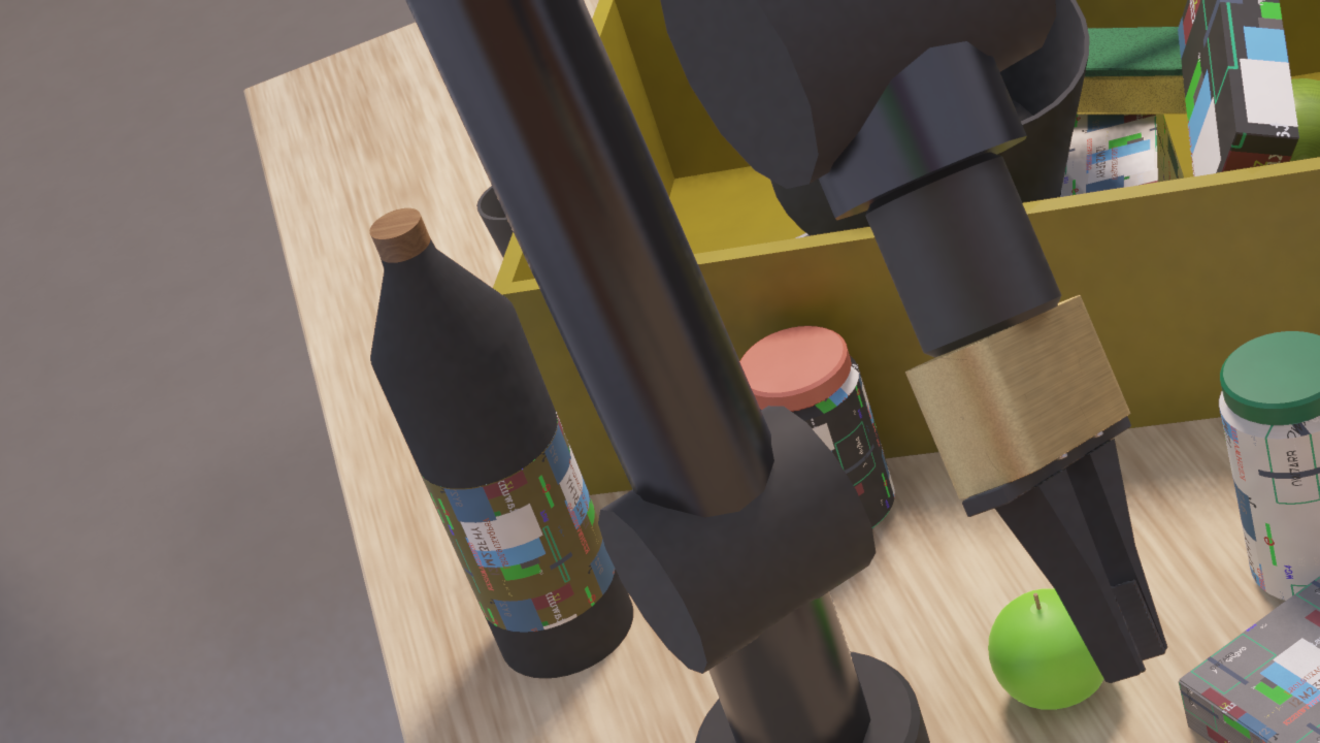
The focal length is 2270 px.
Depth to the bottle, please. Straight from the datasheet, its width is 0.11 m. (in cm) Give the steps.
True size = 11.0 cm, as given
Edges: (419, 471), (555, 410)
Size in the image = sqrt((555 - 419)^2 + (471 - 410)^2) = 149 px
Distance from the camera = focal length * true size / size in the image = 2270 * 11.0 / 149 = 167.6 cm
